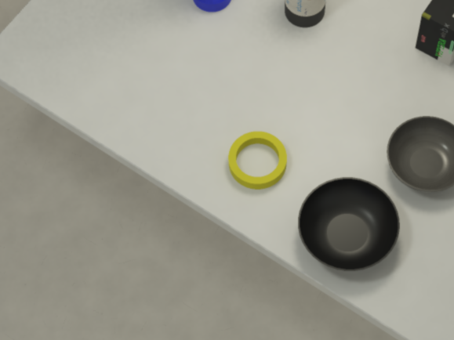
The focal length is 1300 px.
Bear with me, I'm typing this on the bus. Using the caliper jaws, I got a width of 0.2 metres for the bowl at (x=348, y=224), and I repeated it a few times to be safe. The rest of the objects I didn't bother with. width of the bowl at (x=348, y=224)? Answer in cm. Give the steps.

Actual size = 20.0 cm (as stated)
There's nothing to calculate: the width is 20.0 cm.
